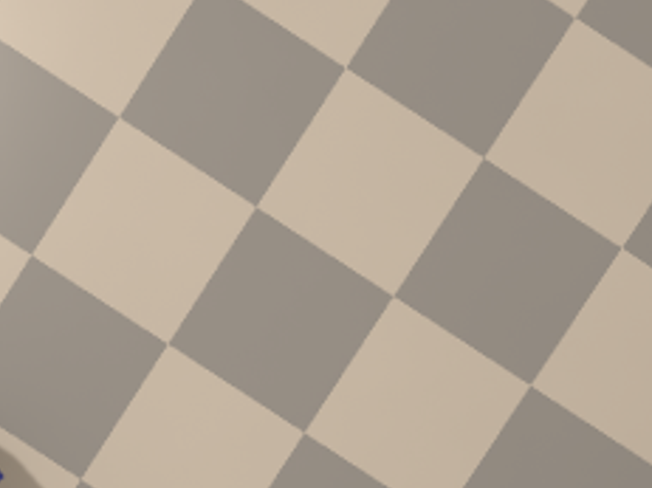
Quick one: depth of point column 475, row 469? 0.232 metres.
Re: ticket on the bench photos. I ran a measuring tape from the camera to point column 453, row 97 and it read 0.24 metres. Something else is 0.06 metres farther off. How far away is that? 0.3 metres.
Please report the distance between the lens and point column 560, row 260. 0.236 metres.
